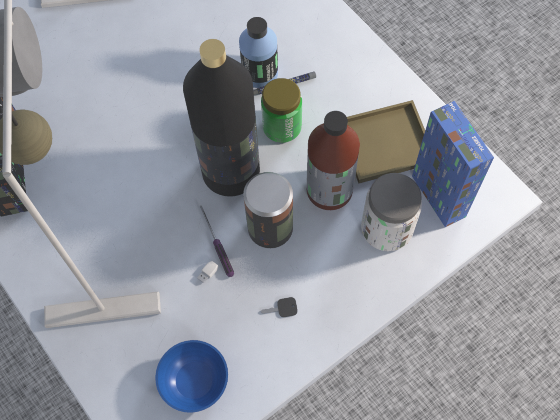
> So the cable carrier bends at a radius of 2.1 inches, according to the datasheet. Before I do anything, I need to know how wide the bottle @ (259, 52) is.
Close to 2 inches.
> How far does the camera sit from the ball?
Approximately 33 inches.
